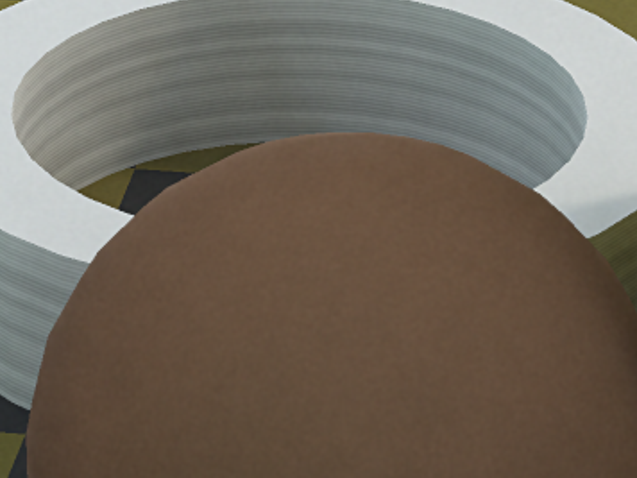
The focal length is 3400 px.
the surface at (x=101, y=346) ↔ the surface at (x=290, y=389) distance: 2.3 centimetres.
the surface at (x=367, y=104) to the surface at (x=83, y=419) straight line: 16.3 centimetres.
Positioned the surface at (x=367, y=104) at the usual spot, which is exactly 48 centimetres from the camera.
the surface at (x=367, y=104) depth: 48 centimetres.
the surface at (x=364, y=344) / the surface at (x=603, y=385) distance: 2.6 centimetres.
